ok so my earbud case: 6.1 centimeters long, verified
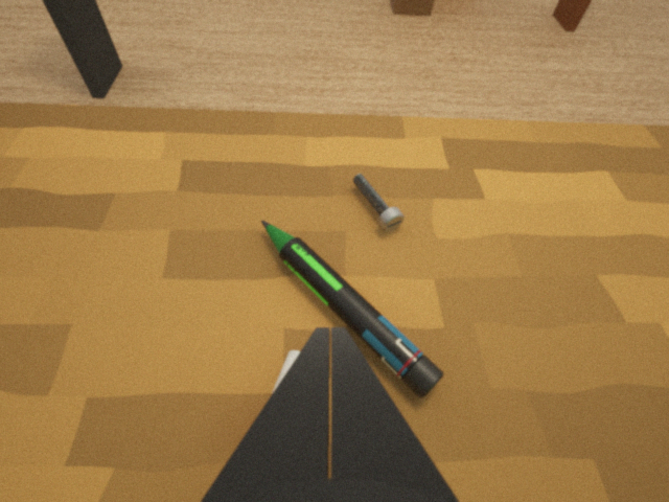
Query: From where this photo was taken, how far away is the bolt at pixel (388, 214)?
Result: approx. 22 centimeters
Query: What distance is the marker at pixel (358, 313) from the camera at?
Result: approx. 18 centimeters
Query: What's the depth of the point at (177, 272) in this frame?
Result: approx. 20.6 centimeters
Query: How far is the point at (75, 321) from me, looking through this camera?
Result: approx. 18.6 centimeters
